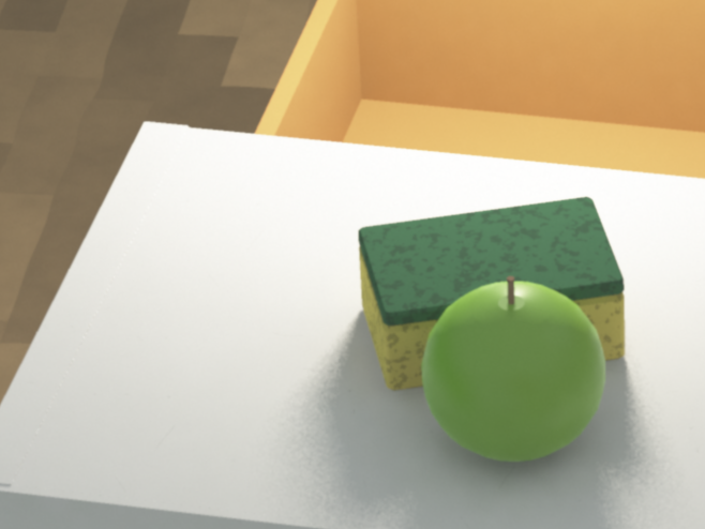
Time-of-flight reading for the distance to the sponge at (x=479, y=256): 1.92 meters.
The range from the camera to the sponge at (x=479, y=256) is 1.92 meters.
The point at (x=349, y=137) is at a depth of 2.29 meters.
